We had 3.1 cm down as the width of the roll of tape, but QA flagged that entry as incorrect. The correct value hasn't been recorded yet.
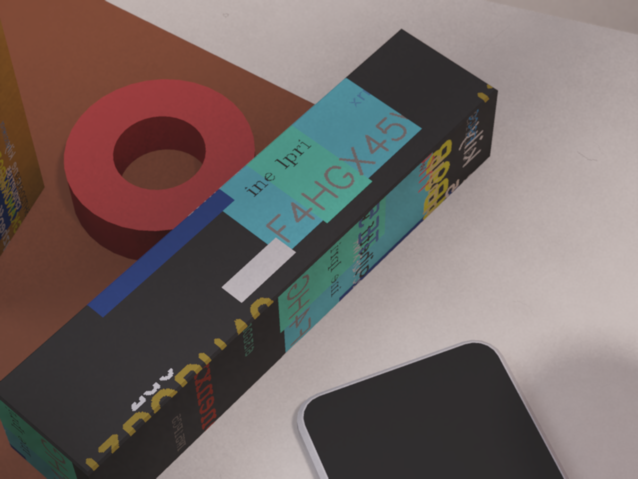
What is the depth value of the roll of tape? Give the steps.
Actual size ≈ 6.6 cm
Edge pixels: (76, 216), (217, 92)
Size in the image = sqrt((217 - 76)^2 + (216 - 92)^2) = 188 px
Focal length ≈ 1590 px
Depth = focal length * actual size / size in the image = 1590 * 6.6 / 188 = 55.8 cm
